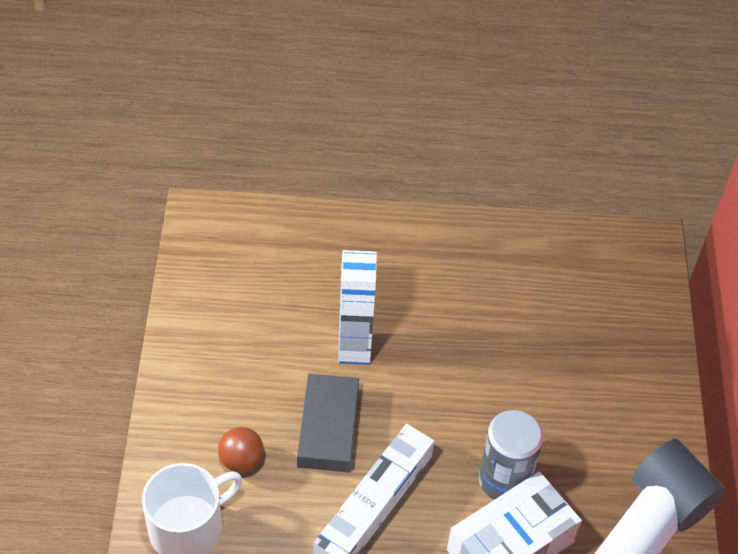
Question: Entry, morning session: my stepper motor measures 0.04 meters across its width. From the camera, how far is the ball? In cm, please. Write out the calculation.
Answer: Actual span ≈ 5.6 cm
Edges: (218, 449), (263, 449)
Apparent span = 263 − 218 = 45 px
Focal length ≈ 1390 px
Distance = focal length × actual span ÷ apparent span = 1390 × 5.6 ÷ 45 = 173.0 cm
